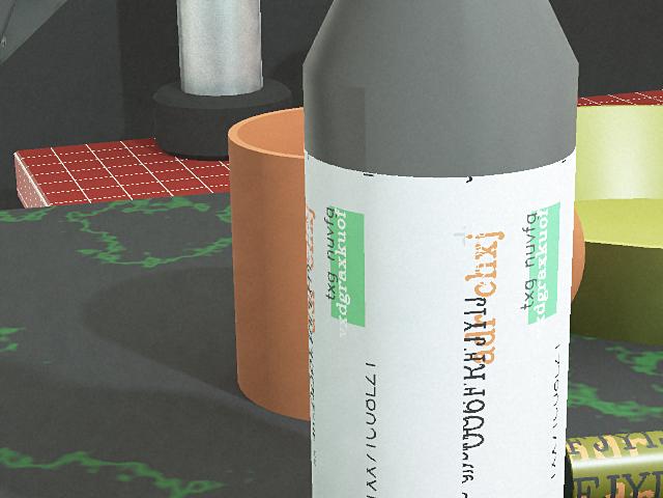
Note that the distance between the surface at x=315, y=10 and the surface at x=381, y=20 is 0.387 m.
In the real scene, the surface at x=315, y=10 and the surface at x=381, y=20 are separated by 0.387 m, point to point.
